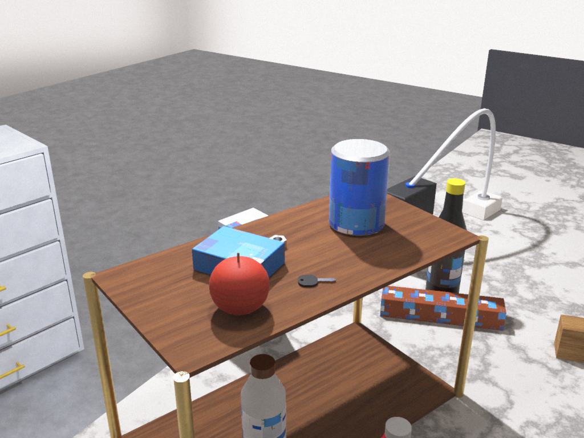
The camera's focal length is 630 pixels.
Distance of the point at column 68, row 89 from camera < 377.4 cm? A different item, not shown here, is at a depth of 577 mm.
No
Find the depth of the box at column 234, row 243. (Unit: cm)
74.4
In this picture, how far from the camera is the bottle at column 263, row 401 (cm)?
74.9
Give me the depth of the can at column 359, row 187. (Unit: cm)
78.4
